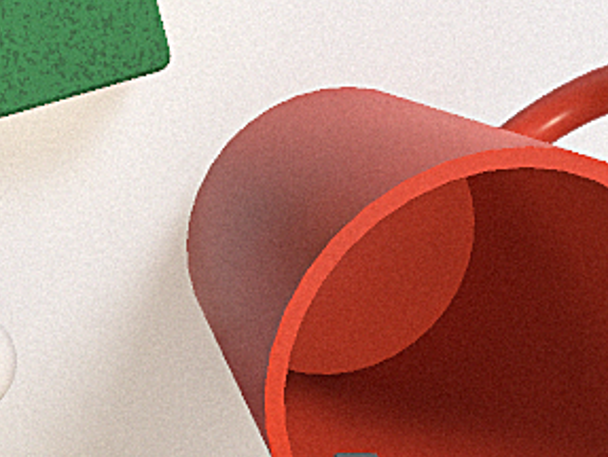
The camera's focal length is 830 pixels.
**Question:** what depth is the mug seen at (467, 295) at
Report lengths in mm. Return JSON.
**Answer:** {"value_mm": 209}

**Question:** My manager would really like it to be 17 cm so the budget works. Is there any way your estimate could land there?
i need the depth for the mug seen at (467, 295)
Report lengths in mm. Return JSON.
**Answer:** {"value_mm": 209}

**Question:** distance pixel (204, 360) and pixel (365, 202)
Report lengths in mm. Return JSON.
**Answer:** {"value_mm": 96}

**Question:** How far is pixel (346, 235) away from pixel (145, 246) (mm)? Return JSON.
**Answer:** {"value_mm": 83}

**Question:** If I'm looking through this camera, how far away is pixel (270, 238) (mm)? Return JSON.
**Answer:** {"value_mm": 138}

